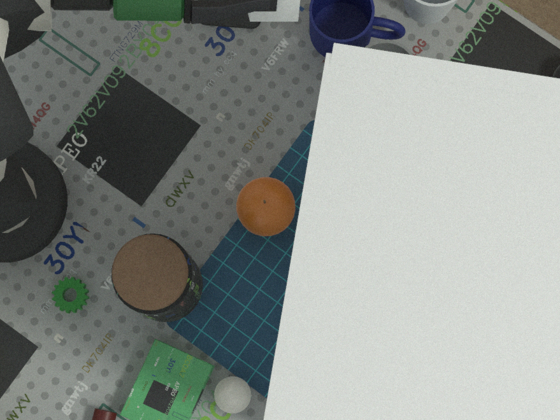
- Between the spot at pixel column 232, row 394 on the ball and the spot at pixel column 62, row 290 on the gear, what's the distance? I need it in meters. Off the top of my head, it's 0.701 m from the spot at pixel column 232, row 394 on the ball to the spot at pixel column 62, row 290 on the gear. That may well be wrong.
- About 0.224 m.
